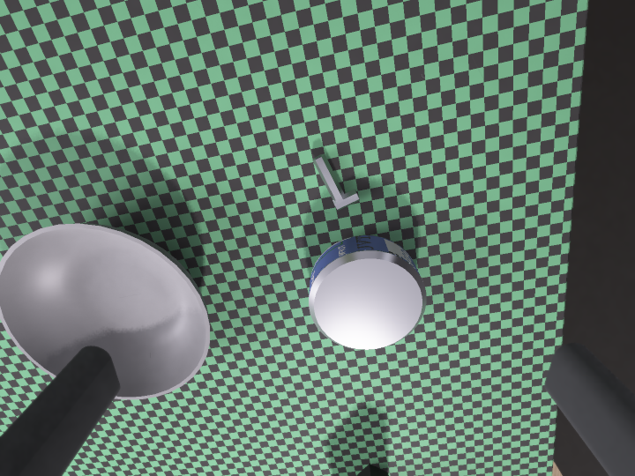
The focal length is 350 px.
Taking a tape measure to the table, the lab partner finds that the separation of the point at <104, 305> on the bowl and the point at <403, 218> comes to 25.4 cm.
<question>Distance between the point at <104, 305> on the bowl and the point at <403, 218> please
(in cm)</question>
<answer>25.4</answer>
